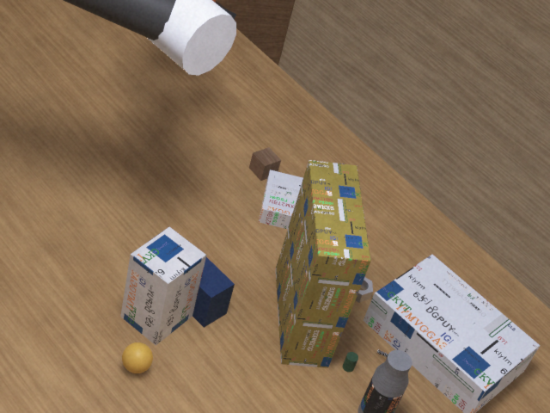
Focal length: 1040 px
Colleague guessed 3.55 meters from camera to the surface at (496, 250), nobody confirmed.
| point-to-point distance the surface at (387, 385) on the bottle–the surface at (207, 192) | 0.44 meters. |
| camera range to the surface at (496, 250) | 2.73 meters. |
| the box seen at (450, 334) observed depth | 1.35 meters. |
